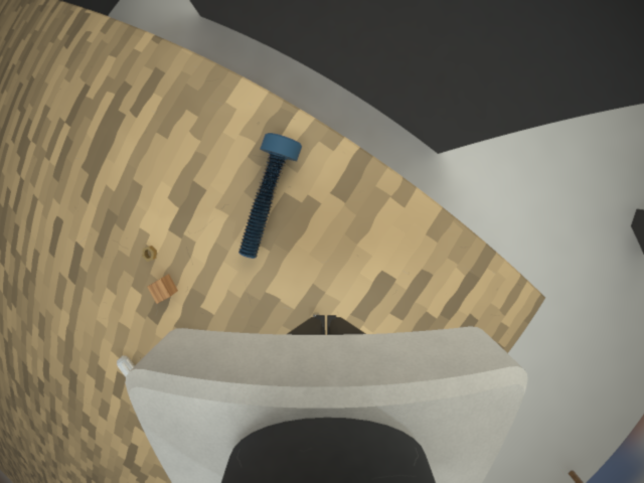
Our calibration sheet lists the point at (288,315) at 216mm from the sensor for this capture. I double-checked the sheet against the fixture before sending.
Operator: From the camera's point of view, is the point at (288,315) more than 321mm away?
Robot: no
